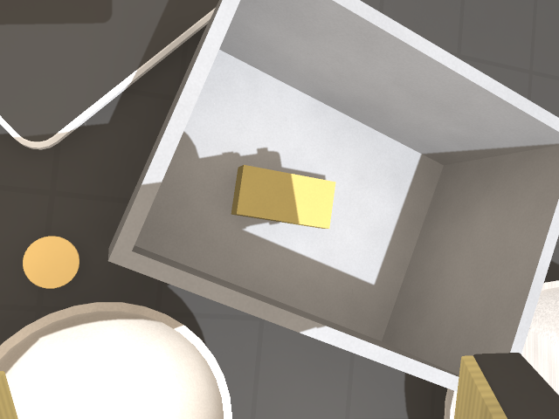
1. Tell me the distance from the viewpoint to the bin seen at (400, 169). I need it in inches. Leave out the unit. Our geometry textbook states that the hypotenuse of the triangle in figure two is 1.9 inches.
9.9
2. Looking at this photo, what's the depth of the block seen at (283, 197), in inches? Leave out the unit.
8.7
